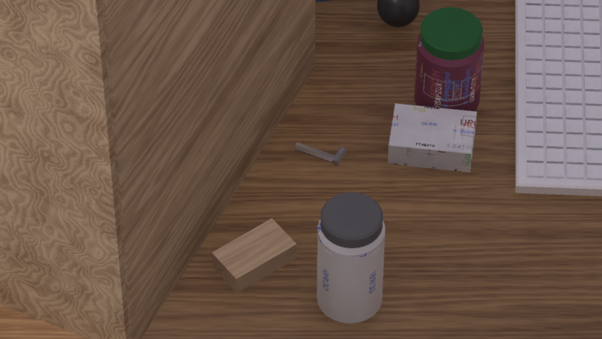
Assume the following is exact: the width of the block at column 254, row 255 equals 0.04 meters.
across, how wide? 0.04 meters
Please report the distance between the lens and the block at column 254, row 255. 2.1 meters
